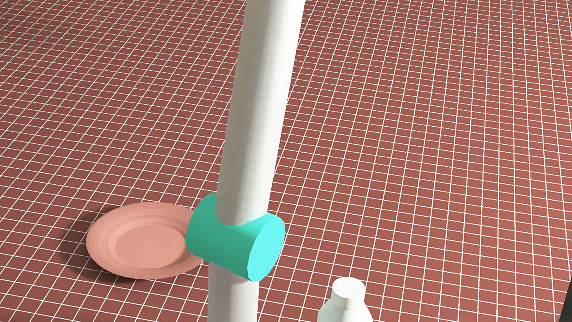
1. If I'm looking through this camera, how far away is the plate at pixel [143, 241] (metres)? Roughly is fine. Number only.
1.09
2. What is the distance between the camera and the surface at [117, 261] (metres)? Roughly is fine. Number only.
1.05
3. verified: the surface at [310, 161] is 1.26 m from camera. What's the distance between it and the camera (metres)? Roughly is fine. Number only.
1.26
